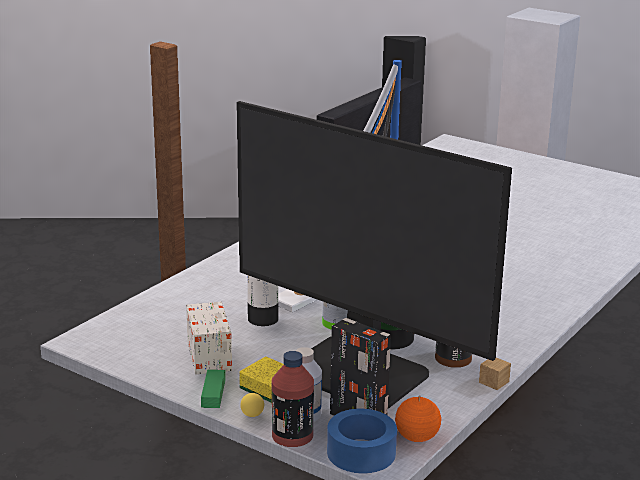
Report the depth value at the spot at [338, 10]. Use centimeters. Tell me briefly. Approximately 427 cm.
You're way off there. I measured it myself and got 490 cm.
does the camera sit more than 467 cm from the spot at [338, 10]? Yes
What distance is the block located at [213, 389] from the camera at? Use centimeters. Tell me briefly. The camera is 223 cm from the block located at [213, 389].
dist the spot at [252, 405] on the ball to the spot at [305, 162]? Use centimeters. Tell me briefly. Straight line: 48 cm.
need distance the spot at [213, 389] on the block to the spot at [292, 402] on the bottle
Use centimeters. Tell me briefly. I get 23 cm.
